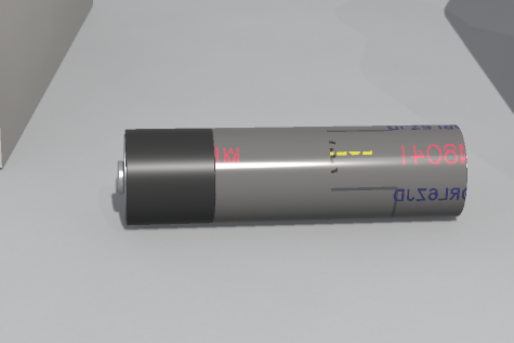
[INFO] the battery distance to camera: 28.2 cm.
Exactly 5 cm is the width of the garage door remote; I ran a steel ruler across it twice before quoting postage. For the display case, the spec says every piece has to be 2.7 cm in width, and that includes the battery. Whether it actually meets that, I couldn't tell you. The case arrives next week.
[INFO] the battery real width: 1.8 cm.
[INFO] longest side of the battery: 6.6 cm.
